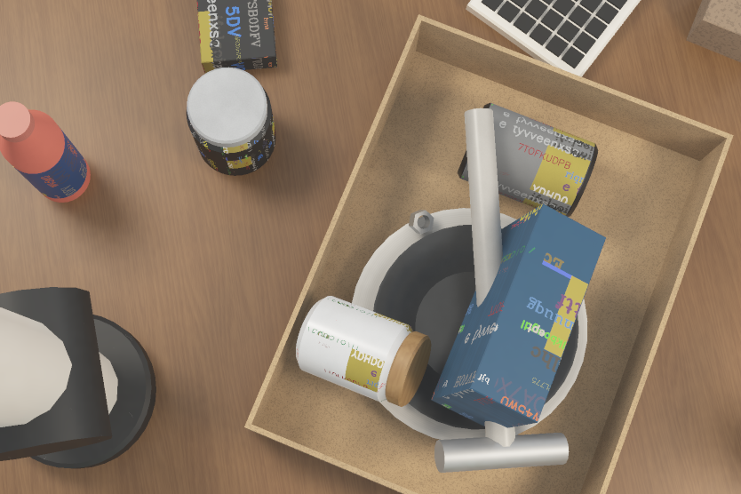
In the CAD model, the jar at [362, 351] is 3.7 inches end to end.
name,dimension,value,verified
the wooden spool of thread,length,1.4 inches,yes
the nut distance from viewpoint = 32.3 inches
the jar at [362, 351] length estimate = 3.7 inches
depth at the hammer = 29.9 inches
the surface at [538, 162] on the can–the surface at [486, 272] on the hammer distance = 3.8 inches
